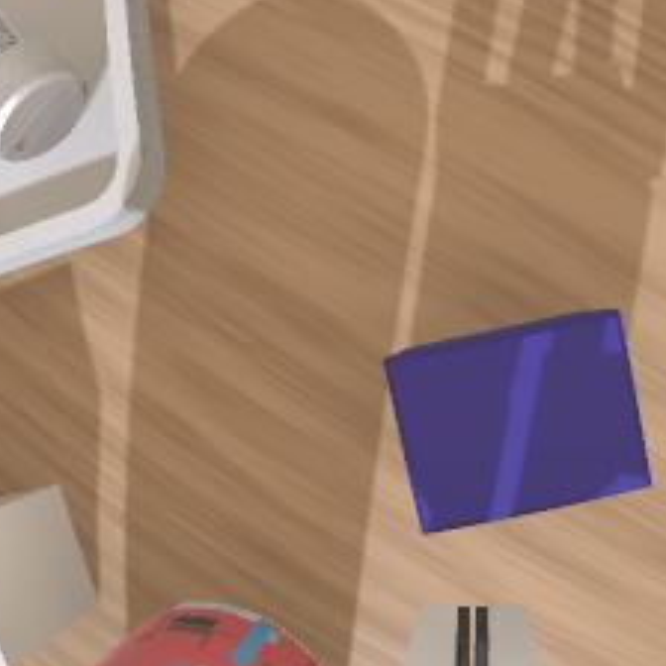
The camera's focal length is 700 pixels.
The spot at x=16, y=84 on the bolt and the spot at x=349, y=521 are 13.8 centimetres apart.
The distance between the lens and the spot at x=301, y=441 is 17.6 centimetres.
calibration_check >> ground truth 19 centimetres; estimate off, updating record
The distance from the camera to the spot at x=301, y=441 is 19 centimetres.
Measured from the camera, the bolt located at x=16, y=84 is 16.8 centimetres away.
